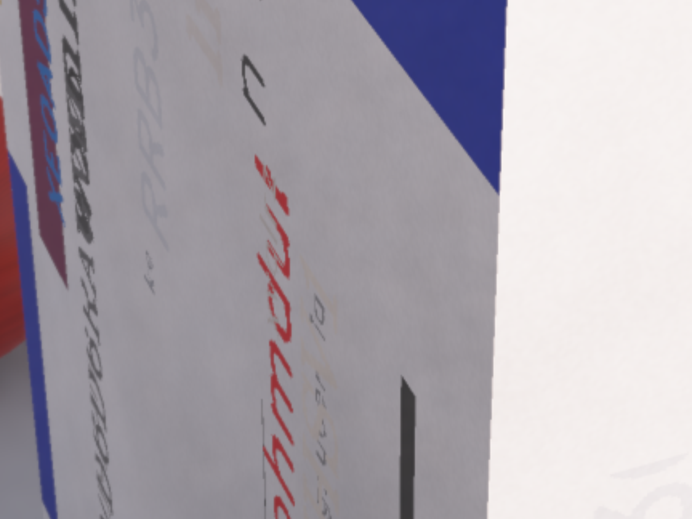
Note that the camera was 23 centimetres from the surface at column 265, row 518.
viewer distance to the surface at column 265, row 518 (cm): 23
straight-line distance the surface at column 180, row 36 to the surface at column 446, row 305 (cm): 6
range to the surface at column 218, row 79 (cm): 21
